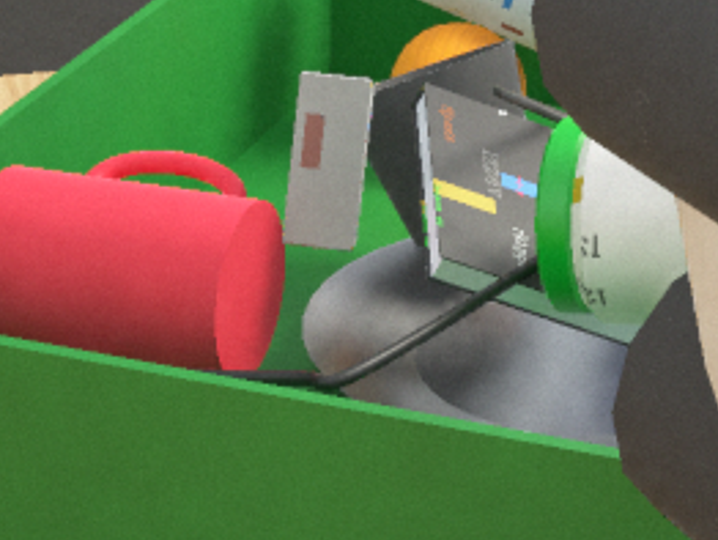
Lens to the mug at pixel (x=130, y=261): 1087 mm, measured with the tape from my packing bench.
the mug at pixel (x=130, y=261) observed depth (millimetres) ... 1087
